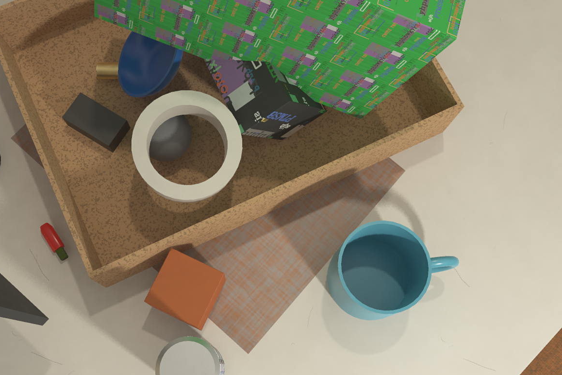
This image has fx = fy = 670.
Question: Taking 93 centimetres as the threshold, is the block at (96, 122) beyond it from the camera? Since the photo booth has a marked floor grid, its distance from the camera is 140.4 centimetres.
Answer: Yes

